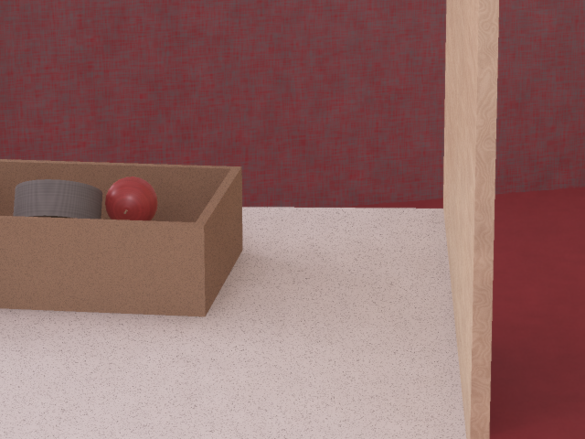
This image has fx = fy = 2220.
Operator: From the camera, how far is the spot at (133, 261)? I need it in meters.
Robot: 2.8m
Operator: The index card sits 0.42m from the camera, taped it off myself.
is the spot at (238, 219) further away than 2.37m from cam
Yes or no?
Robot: yes
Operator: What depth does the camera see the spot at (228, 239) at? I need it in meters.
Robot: 2.97m
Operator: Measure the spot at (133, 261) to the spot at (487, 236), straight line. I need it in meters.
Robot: 0.68m
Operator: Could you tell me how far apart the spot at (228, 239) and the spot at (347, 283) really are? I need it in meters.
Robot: 0.17m
